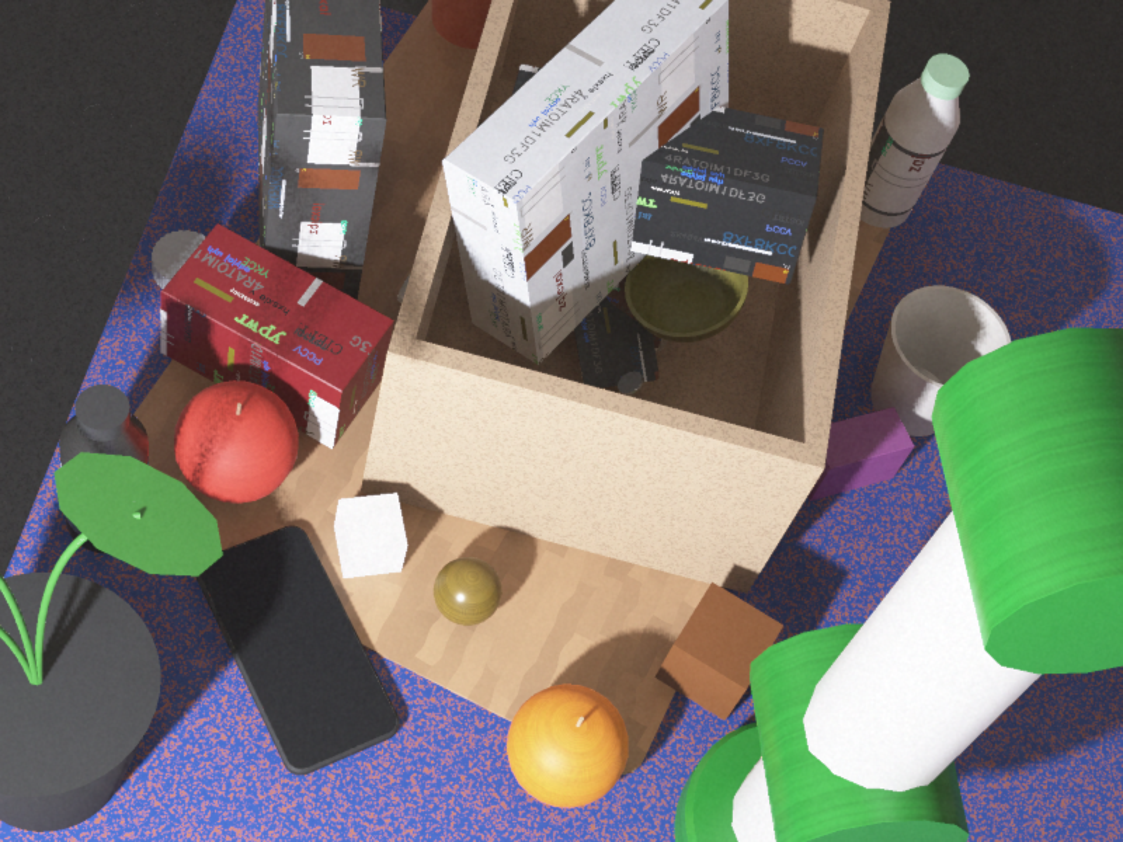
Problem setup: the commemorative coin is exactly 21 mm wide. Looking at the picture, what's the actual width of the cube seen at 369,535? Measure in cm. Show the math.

Distance ~ 117.9 cm
Edges: (337, 539), (402, 531)
Size in the image = sqrt((402 - 337)**2 + (539 - 531)**2) = 65 px
Focal length ~ 1910 px
Real size = distance * size in the image / focal length = 117.9 * 65 / 1910 = 4.0 cm
